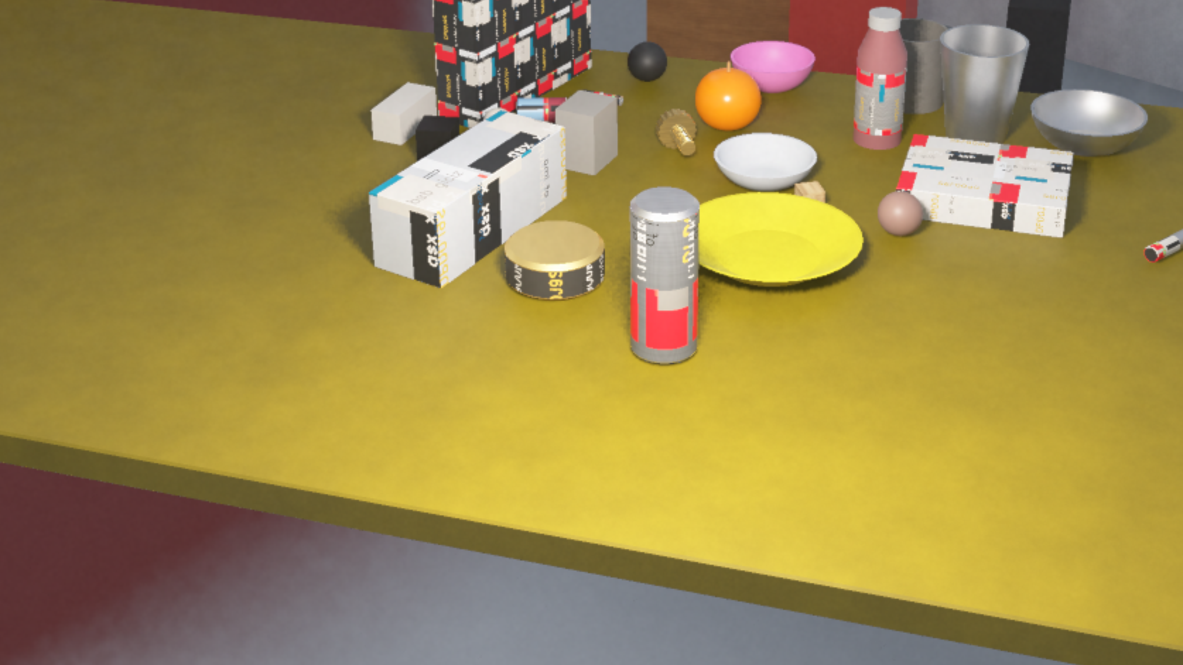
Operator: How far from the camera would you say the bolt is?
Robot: 5.6 feet
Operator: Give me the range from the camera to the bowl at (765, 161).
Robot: 5.5 feet
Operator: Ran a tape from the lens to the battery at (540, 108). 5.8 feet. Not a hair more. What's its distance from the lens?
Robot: 5.8 feet
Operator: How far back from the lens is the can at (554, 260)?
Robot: 4.8 feet
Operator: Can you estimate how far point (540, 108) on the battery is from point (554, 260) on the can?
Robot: 1.1 feet
